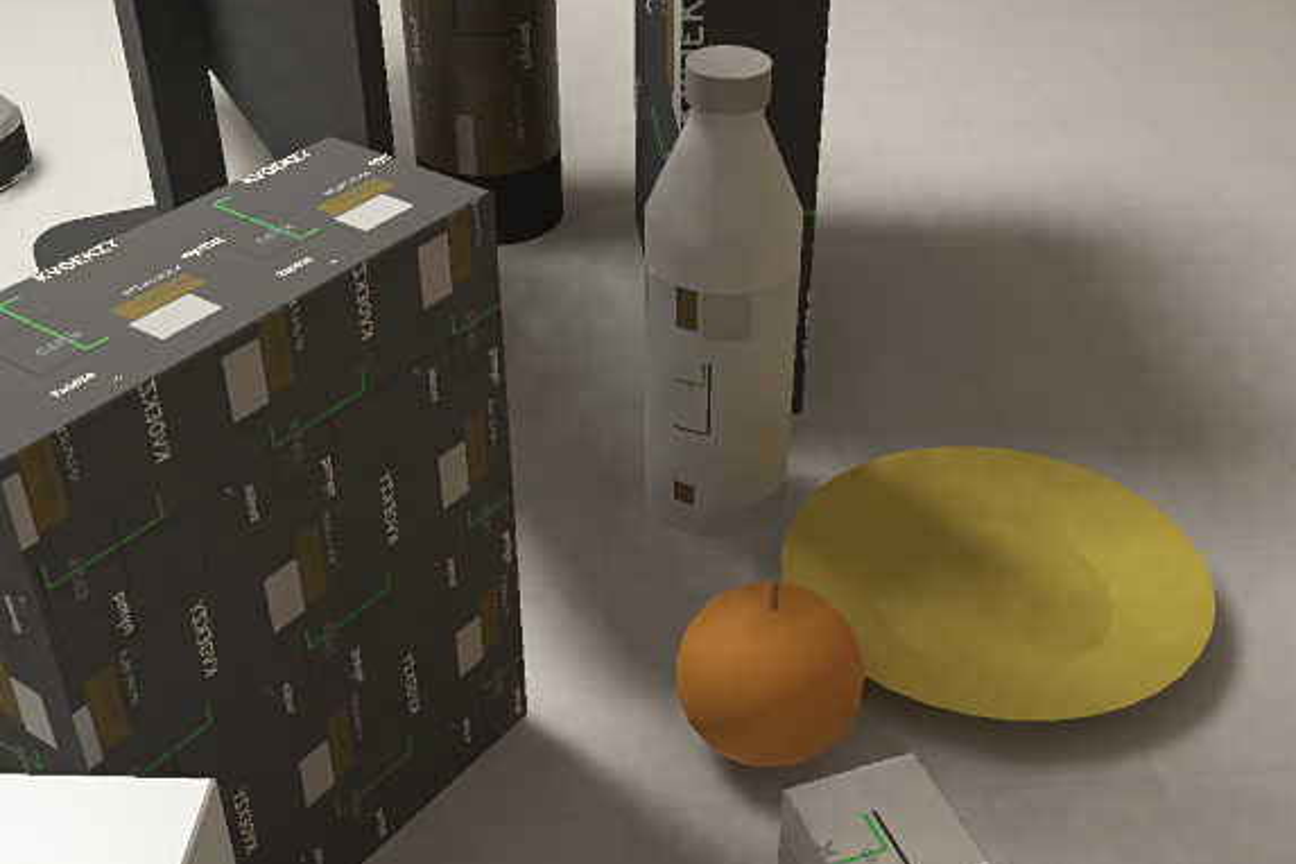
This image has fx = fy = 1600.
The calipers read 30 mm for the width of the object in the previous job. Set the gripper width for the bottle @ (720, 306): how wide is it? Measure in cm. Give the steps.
Depth ~ 59.2 cm
Edges: (645, 291), (797, 291)
Size in pixels = 797 - 645 = 152 px
True size = depth * size in pixels / focal length = 59.2 * 152 / 1600 = 5.6 cm
